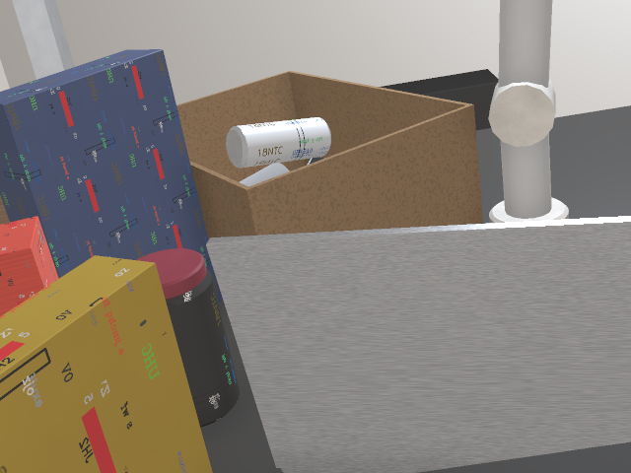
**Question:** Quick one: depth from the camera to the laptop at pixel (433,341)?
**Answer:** Around 52.4cm.

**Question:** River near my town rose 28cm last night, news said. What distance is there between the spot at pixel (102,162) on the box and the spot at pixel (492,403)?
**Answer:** It comes to 43.8cm.

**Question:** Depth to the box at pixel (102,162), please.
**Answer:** The box at pixel (102,162) sits about 76.2cm away.

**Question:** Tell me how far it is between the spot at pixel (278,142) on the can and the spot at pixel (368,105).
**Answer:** Approximately 14.4cm.

